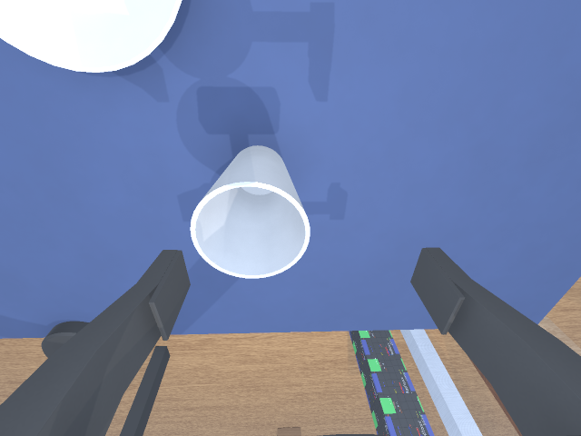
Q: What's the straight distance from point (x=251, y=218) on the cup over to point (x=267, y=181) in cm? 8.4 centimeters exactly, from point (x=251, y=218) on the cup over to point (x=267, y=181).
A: That's given as 8.4 centimeters.
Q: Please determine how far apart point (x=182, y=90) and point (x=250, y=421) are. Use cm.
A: 256.8 centimeters
